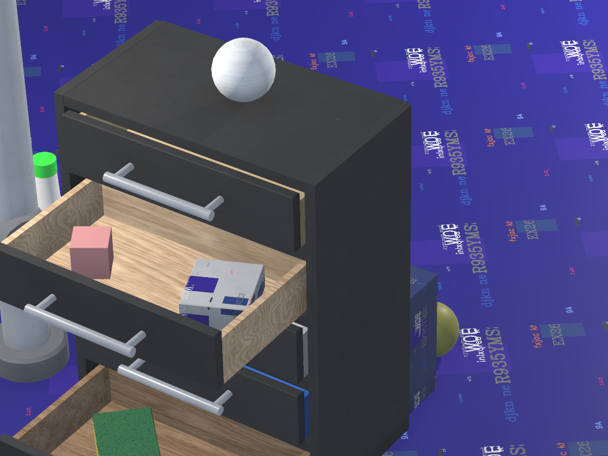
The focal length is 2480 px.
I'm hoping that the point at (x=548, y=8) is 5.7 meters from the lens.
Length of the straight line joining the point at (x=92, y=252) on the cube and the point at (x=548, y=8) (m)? 1.22 meters.
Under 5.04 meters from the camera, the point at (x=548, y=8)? Yes.
